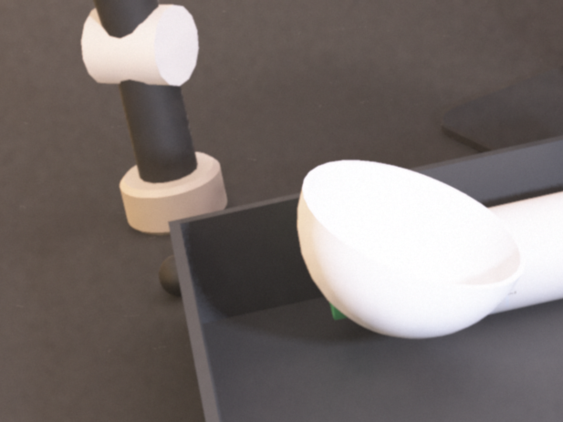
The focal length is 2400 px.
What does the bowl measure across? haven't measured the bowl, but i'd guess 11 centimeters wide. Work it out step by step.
Depth ≈ 136.4 cm
Opposite edges: (299, 202), (500, 303)
Apparent size = sqrt((500 - 299)^2 + (303 - 202)^2) = 225 px
True size = depth * apparent size / focal length = 136.4 * 225 / 2400 = 12.8 cm
